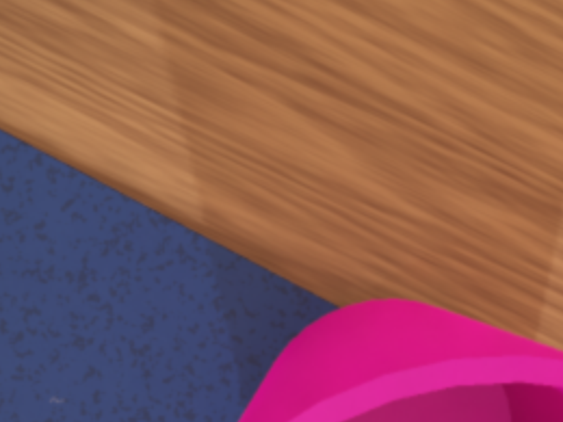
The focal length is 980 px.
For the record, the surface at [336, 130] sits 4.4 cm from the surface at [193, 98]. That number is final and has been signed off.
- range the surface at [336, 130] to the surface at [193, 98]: 4.4 cm
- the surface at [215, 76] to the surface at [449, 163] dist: 7.6 cm
